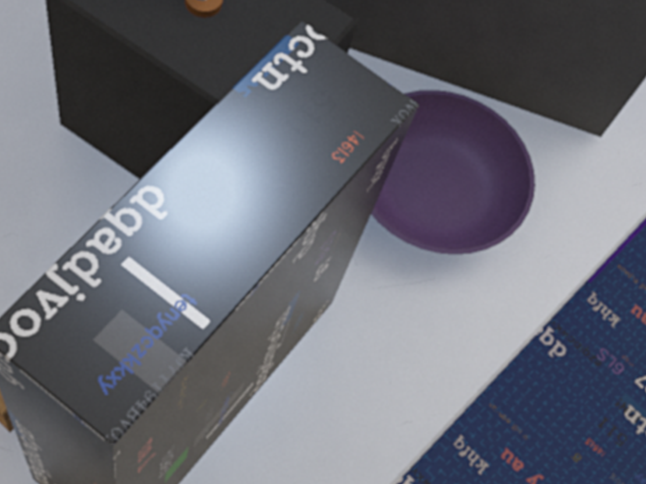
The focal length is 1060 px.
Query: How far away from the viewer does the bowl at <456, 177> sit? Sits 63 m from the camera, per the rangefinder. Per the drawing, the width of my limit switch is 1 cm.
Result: It looks closer to 62.8 cm, so I'd double-check that 63 m.
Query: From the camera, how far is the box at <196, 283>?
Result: 36 cm
